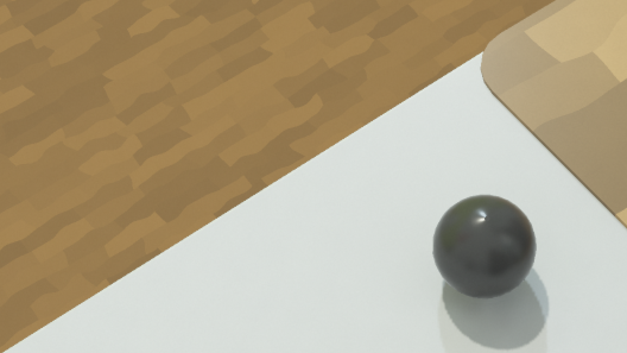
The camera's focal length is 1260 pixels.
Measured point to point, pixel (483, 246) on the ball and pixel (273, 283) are 6.7 centimeters apart.
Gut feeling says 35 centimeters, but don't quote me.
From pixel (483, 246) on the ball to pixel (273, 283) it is 6.7 centimeters.
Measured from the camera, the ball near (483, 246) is 34.5 centimeters away.
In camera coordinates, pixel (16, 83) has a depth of 137.9 centimeters.
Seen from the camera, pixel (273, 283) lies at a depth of 37.4 centimeters.
